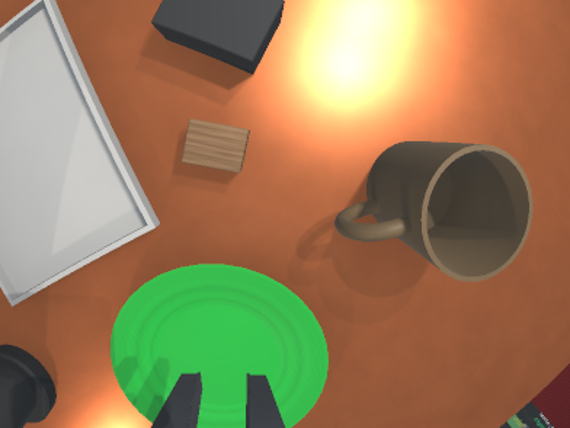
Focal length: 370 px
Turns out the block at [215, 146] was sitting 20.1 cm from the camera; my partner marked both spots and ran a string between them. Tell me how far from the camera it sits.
The block at [215, 146] sits 20.1 cm from the camera.
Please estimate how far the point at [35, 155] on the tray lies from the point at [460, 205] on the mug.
The straight-line distance between the point at [35, 155] on the tray and the point at [460, 205] on the mug is 28.4 cm.
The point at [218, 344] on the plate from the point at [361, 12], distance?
The direct distance between the point at [218, 344] on the plate and the point at [361, 12] works out to 24.4 cm.
